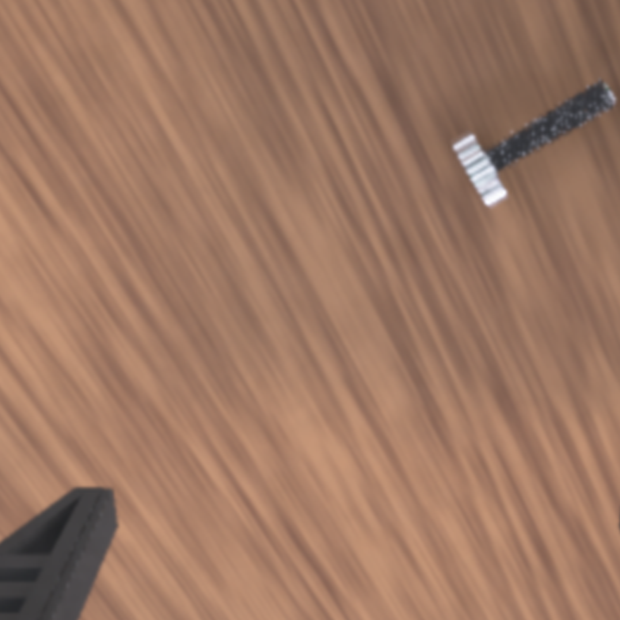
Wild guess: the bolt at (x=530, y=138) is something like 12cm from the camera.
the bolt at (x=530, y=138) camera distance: 14.4cm.
